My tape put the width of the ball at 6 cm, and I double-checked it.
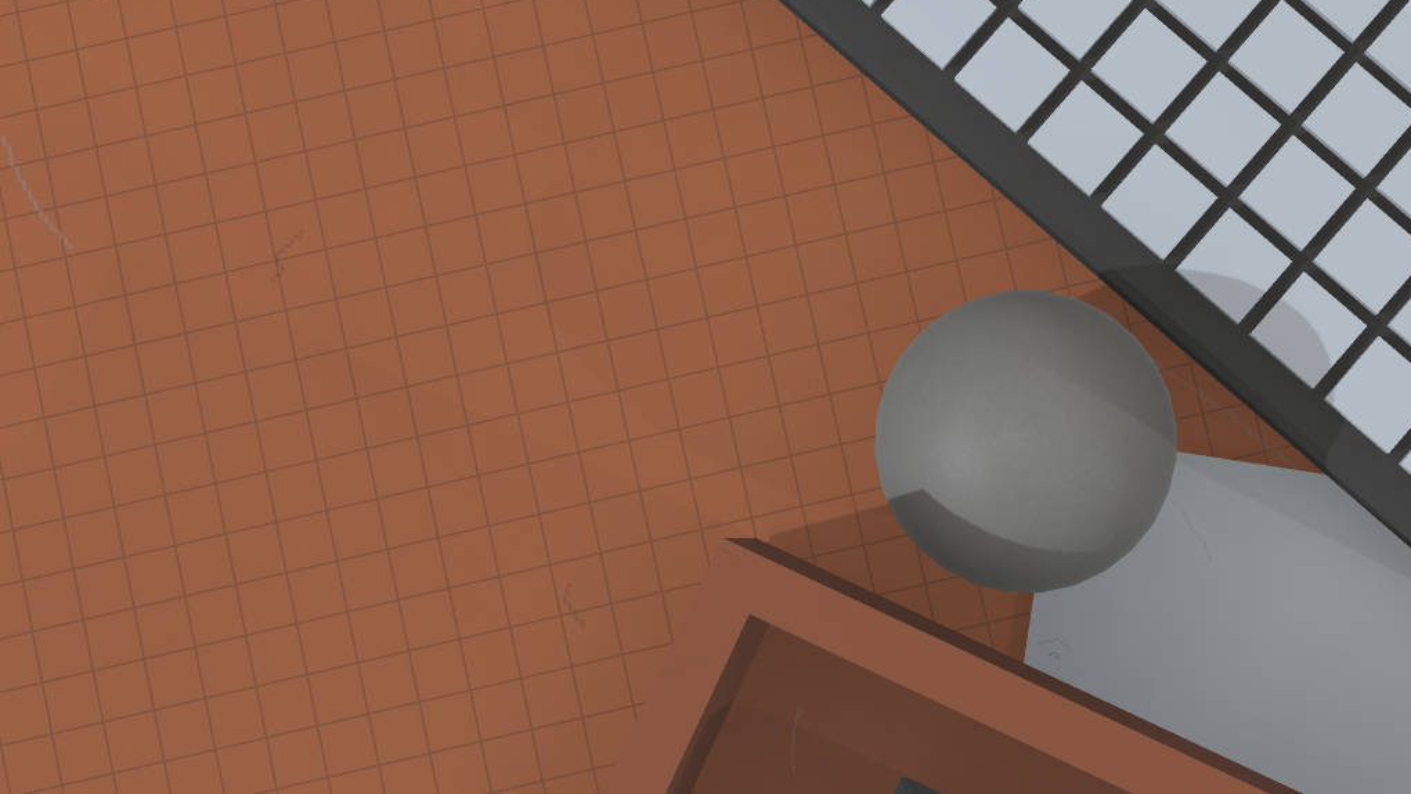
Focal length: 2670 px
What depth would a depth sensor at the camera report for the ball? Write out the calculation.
Real size = 6.0 cm (from the question)
Opposite edges: (876, 441), (1176, 441)
Size in the image = 1176 - 876 = 300 px
Distance from the camera = focal length * real size / size in the image = 2670 * 6.0 / 300 = 53.4 cm
